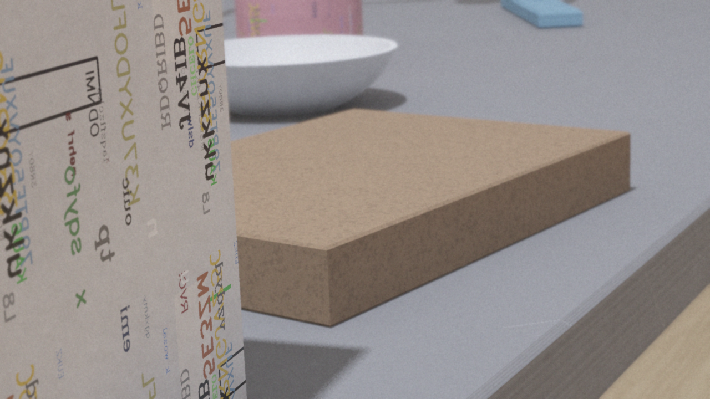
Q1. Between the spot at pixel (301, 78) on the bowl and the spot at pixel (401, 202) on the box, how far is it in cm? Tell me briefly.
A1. Roughly 24.2 centimeters in a straight line.

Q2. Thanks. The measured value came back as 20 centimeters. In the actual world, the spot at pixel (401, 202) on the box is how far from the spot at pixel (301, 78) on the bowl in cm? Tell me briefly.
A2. According to the information above, 20 centimeters.

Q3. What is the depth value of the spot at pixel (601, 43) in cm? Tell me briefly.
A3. Depth: 69.5 centimeters.

